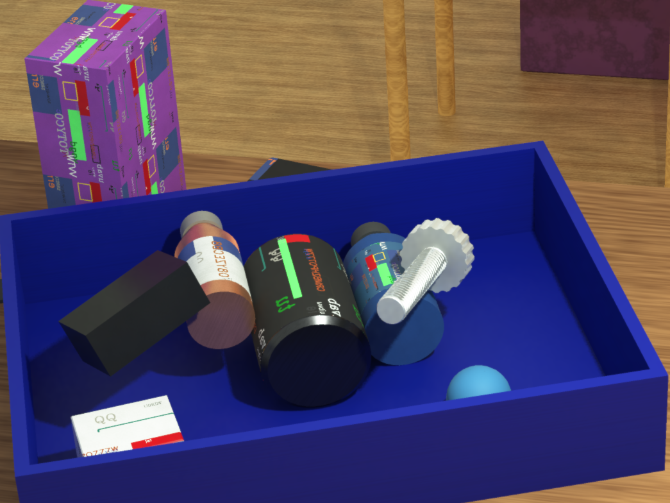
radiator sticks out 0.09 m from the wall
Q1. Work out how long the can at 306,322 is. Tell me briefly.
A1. I make the can at 306,322 about 0.13 m.

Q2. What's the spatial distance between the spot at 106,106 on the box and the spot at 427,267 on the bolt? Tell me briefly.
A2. I get 0.27 m.

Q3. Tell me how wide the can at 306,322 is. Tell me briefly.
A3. Close to 0.07 m.

